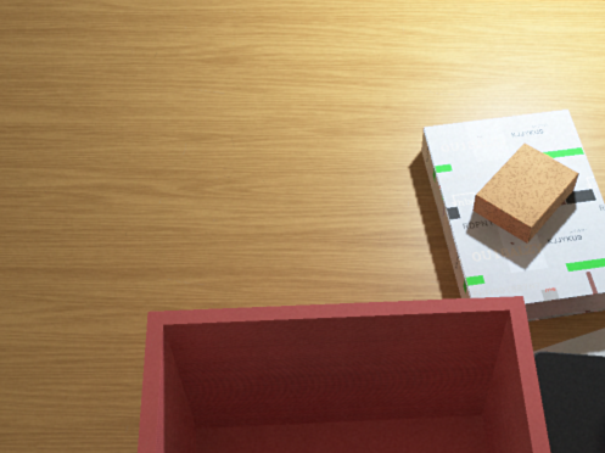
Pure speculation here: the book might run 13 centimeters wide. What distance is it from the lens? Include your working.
Actual size ≈ 15.2 cm
Endpoints: (446, 238), (600, 197)
Apparent size = √((600 - 446)² + (238 - 197)²) = 159 px
Focal length ≈ 960 px
Distance = focal length × actual size / apparent size = 960 × 15.2 / 159 = 91.8 cm
